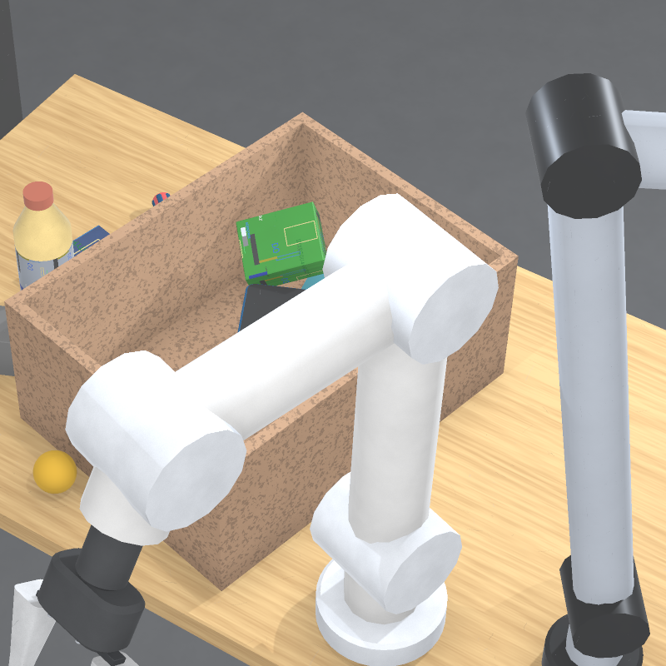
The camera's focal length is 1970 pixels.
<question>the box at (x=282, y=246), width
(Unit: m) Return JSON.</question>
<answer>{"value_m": 0.09}</answer>
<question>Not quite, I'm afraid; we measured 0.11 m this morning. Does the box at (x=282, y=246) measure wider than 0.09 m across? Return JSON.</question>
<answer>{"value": true}</answer>
